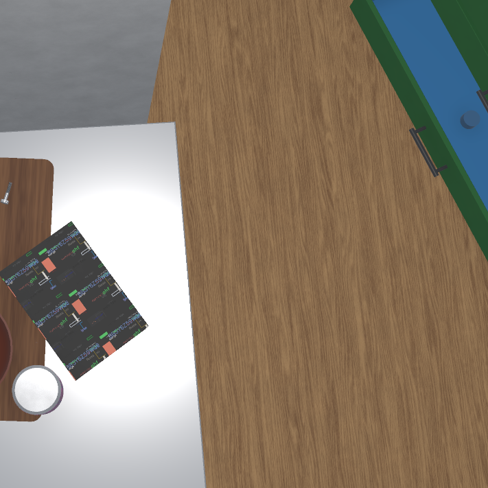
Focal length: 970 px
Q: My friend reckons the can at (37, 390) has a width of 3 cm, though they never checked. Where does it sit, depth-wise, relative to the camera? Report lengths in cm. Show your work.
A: Actual size ≈ 6.8 cm
Endpoints: (12, 389), (63, 389)
Size in the image = 63 − 12 = 51 px
Distance from the camera = focal length × actual size / size in the image = 970 × 6.8 / 51 = 129.3 cm
